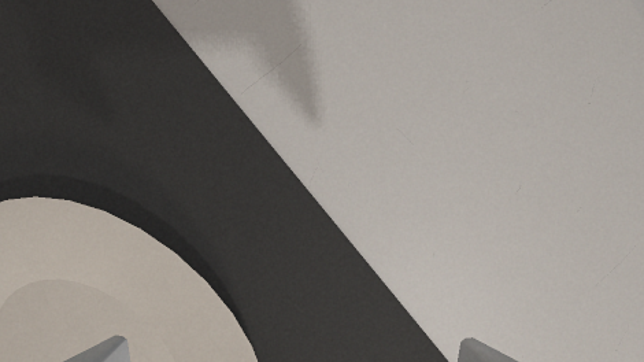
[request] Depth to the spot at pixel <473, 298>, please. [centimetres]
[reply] 24.6
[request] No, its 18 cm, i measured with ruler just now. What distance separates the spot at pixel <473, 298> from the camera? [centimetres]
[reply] 18
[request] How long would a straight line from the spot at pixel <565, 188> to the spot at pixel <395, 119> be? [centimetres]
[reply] 8
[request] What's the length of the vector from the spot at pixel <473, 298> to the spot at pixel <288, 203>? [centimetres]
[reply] 8.7
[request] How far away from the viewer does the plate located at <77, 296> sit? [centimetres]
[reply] 17
